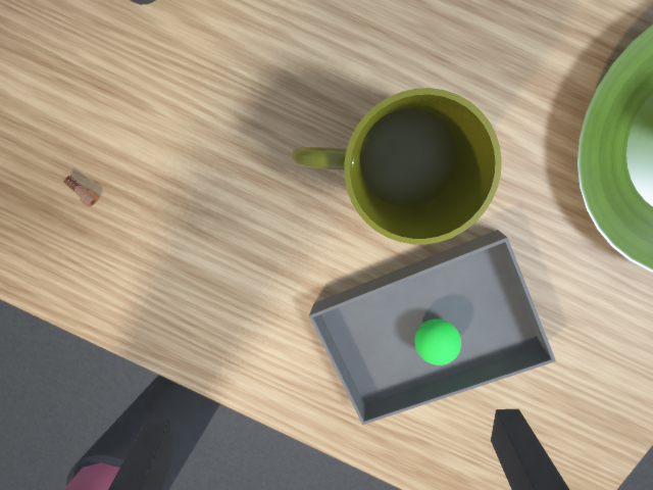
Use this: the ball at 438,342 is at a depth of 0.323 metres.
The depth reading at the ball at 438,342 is 0.323 metres.
